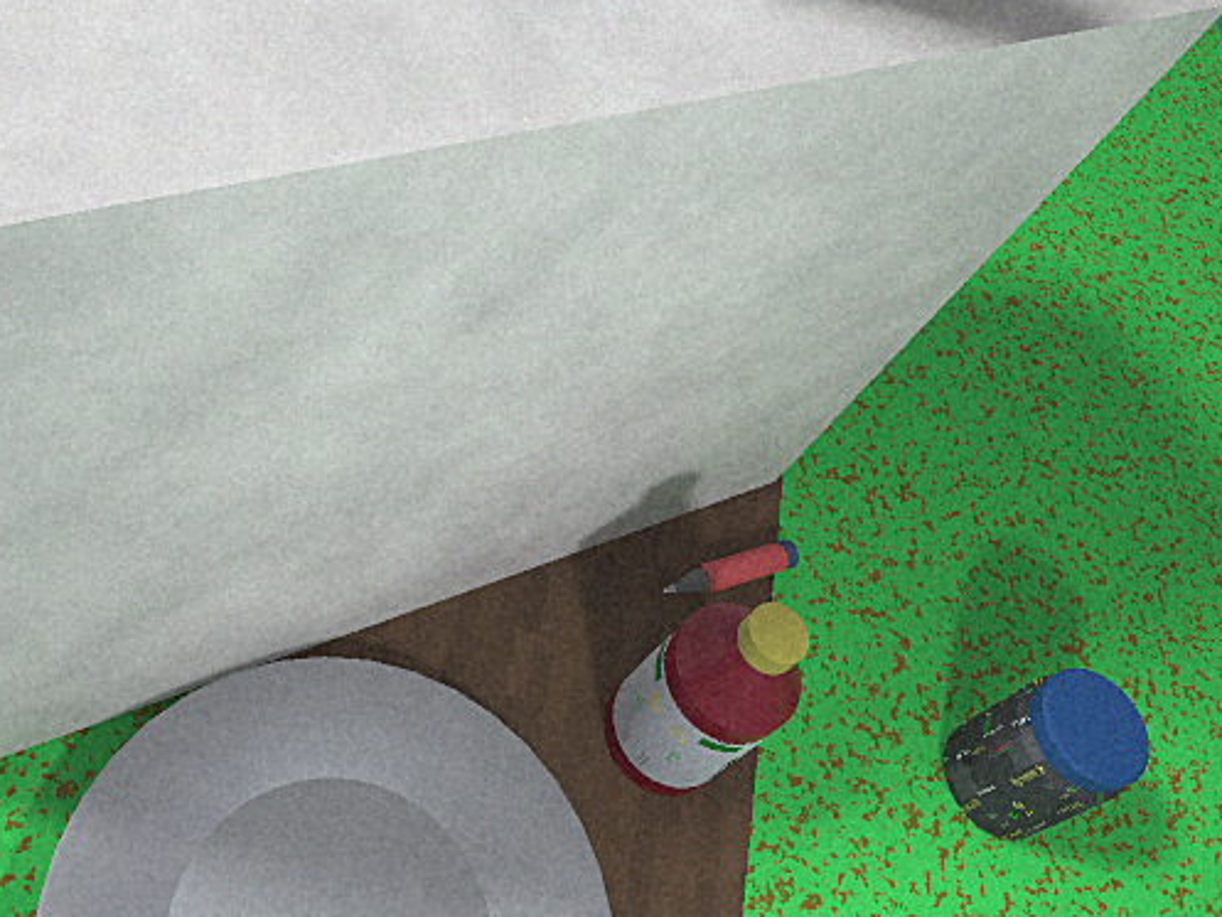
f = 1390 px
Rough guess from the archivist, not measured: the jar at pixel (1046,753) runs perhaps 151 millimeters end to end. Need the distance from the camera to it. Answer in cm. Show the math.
Actual size ≈ 10.9 cm
Opposite edges: (954, 798), (1134, 708)
Apparent size = sqrt((1134 - 954)^2 + (798 - 708)^2) = 201 px
Depth = focal length * actual size / apparent size = 1390 * 10.9 / 201 = 75.4 cm
